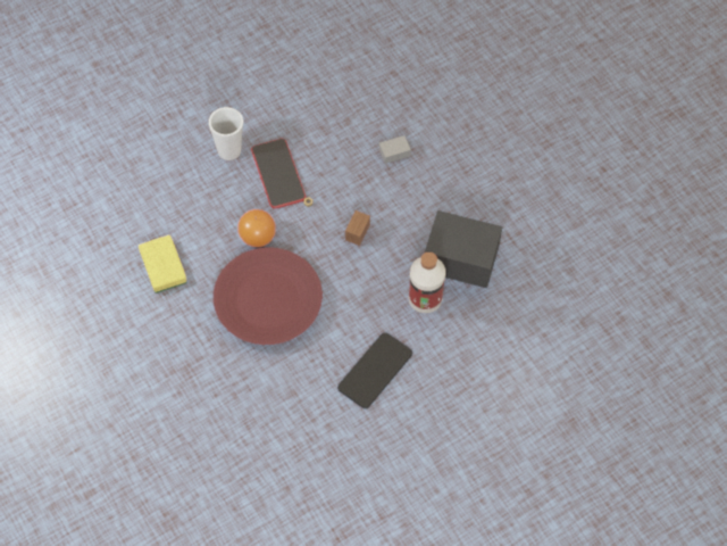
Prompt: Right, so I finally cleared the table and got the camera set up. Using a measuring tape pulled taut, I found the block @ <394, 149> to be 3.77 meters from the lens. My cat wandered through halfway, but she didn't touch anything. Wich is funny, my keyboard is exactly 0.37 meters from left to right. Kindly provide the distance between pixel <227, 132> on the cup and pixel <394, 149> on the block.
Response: Straight line: 0.41 meters.

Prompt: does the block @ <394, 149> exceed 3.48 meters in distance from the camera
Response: Yes

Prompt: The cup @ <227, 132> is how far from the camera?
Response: The depth is 3.78 meters.

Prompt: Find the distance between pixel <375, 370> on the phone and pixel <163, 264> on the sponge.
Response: I get 0.55 meters.

